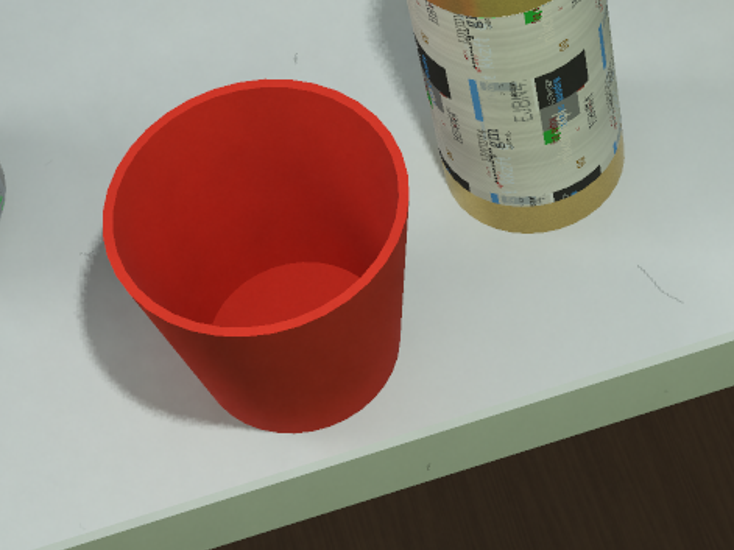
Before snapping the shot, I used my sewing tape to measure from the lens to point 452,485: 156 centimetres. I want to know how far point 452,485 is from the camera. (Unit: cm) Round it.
156 centimetres.
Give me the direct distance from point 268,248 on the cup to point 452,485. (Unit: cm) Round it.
About 73 centimetres.
